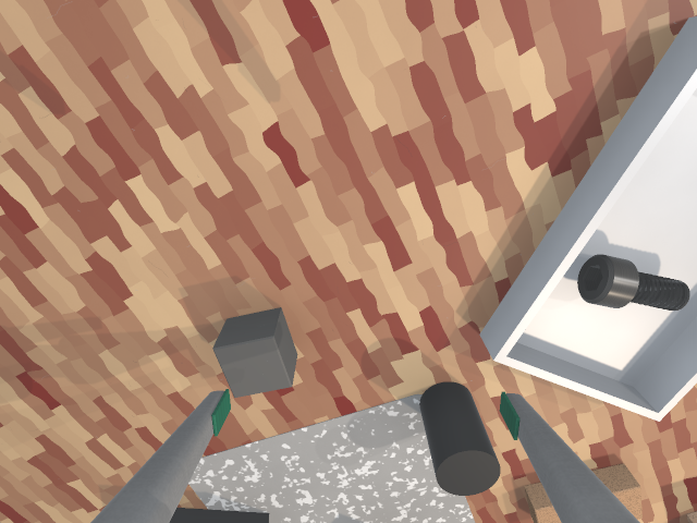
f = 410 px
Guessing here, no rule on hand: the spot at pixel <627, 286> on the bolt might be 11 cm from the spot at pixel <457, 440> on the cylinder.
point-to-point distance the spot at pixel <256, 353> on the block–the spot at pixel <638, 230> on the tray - 25 cm
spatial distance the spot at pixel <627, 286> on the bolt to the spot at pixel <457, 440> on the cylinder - 14 cm
